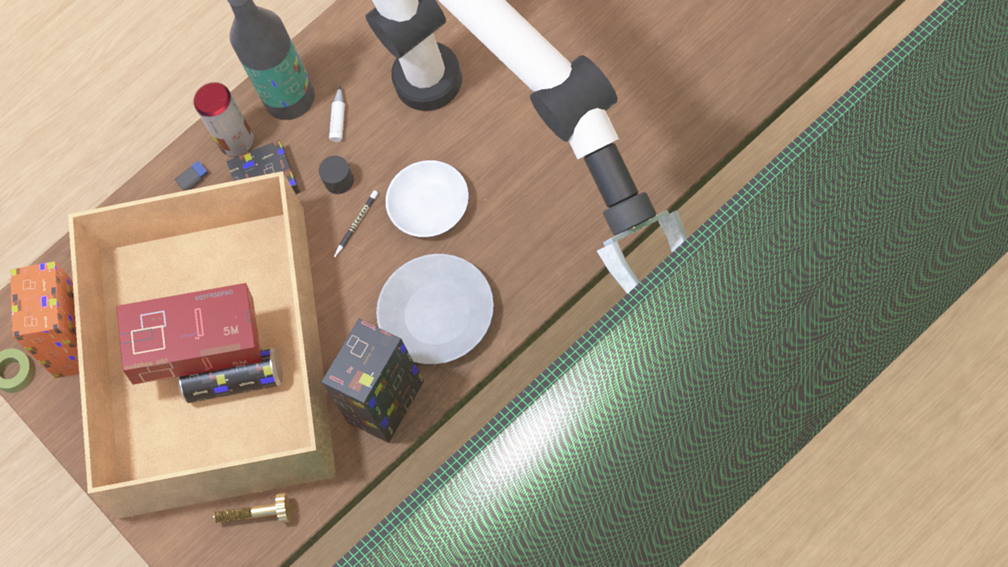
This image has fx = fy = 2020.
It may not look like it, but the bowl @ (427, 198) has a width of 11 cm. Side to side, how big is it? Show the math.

Real size = 11.0 cm (your figure)
Answer: 11.0 cm
